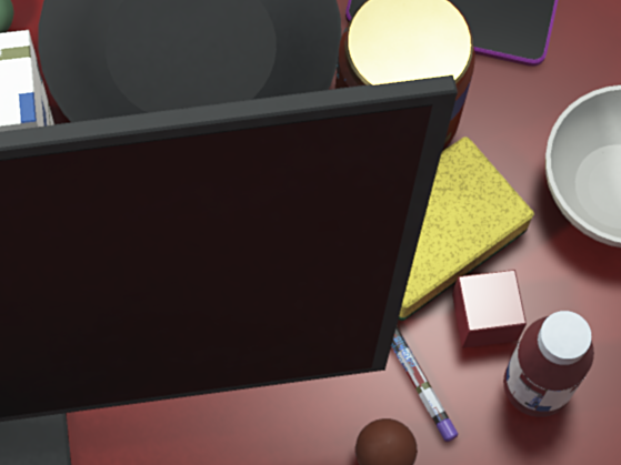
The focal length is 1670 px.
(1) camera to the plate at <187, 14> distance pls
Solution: 119.9 centimeters
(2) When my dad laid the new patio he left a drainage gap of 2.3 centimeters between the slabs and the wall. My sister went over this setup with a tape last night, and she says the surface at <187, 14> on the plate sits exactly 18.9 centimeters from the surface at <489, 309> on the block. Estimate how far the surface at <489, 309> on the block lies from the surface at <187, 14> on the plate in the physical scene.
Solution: 18.9 centimeters
